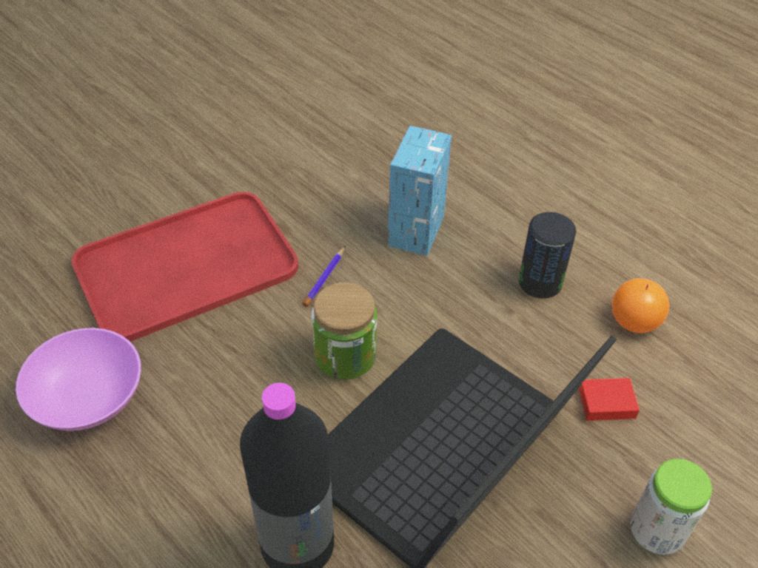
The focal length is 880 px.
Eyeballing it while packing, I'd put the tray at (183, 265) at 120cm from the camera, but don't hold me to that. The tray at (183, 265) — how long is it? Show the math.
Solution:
Depth ≈ 134.2 cm
Endpoints: (87, 301), (278, 226)
Size in the image = sqrt((278 - 87)^2 + (301 - 226)^2) = 205 px
Physical size = depth * size in the image / focal length = 134.2 * 205 / 880 = 31.3 cm
